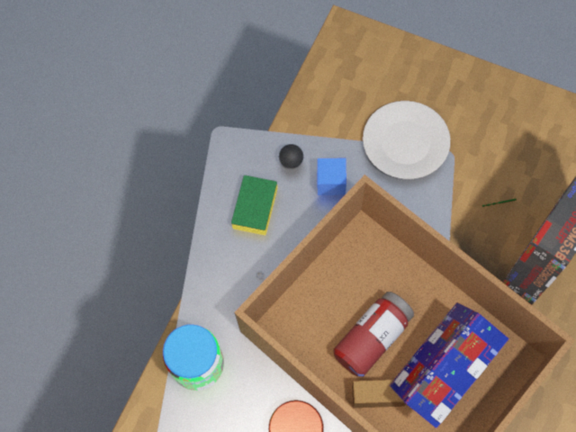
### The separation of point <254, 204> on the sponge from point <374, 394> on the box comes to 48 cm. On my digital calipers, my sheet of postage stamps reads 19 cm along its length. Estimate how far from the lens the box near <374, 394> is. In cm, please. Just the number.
166.4

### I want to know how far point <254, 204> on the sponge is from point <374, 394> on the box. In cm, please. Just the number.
48

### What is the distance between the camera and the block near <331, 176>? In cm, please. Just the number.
184.2

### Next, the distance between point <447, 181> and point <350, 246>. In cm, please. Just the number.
26.7

